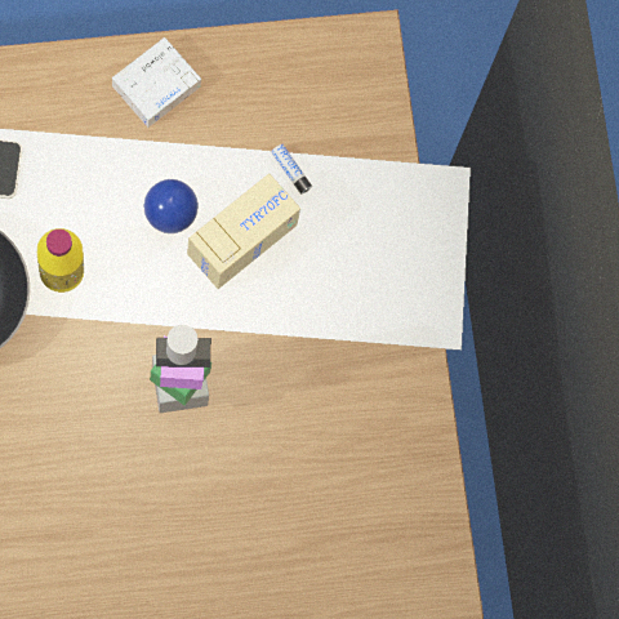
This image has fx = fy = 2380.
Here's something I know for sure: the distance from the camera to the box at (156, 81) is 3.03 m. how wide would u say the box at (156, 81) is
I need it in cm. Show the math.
Distance = 303.0 cm (your figure)
Opposite edges: (128, 104), (184, 60)
Size in pixels = √((184 − 128)² + (104 − 60)²) = 71 px
Real size = distance × size in pixels ÷ focal length = 303.0 × 71 ÷ 2380 = 9.0 cm
